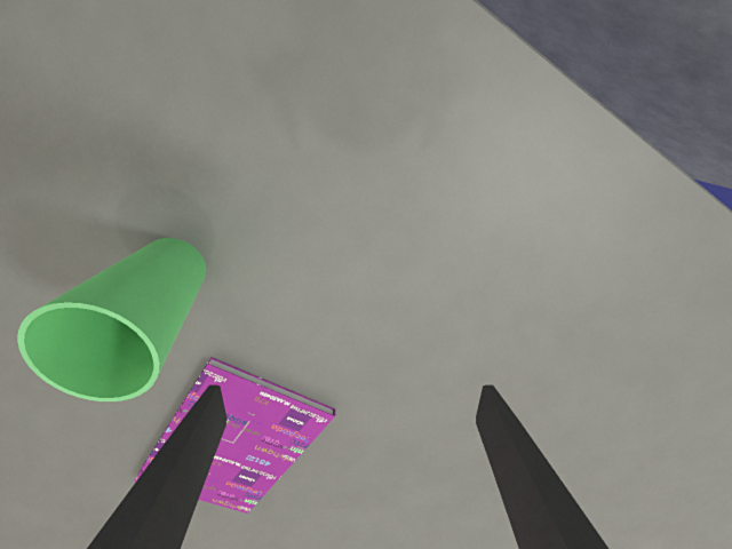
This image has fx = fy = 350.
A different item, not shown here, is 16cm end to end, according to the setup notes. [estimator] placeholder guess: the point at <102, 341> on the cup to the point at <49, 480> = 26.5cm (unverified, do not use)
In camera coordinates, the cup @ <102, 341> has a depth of 23.5cm.
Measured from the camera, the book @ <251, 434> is 38.3cm away.
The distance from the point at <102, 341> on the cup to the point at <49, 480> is 33.1cm.
